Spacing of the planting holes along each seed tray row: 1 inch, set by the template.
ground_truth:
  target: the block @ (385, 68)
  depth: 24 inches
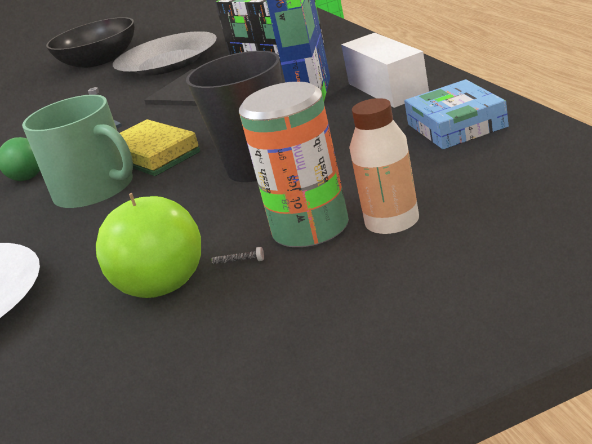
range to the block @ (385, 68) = 24 inches
